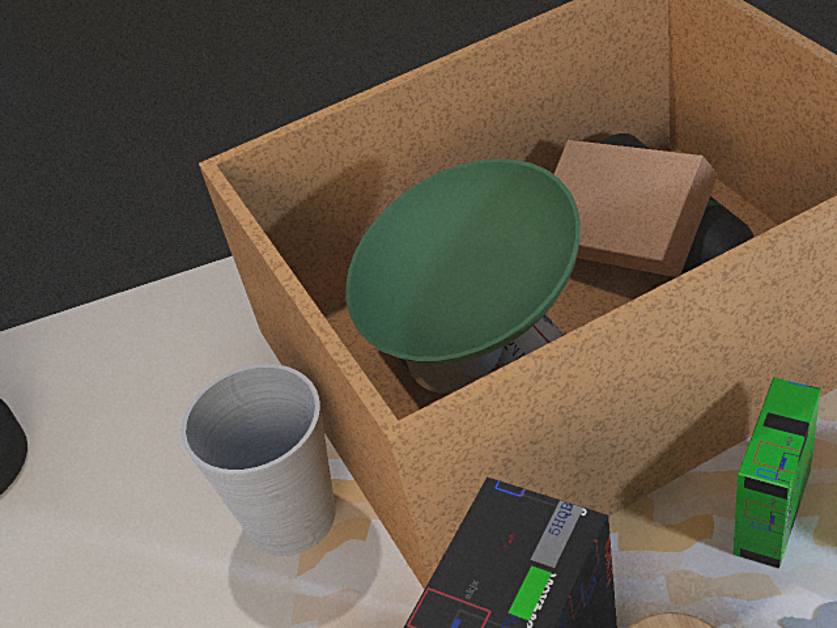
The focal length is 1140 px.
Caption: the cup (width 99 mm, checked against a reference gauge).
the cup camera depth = 968 mm
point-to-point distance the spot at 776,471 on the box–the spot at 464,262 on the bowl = 298 mm
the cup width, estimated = 99 mm
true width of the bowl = 196 mm
